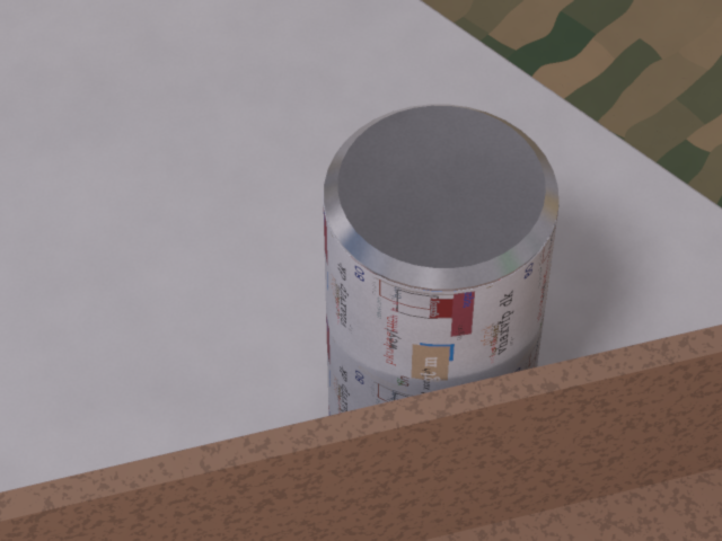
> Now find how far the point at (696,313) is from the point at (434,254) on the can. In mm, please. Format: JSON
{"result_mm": 167}
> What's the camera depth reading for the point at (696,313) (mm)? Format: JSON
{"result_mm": 660}
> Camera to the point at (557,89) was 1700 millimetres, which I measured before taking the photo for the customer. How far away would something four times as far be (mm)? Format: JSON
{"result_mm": 6800}
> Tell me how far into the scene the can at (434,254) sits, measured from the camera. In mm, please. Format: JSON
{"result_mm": 533}
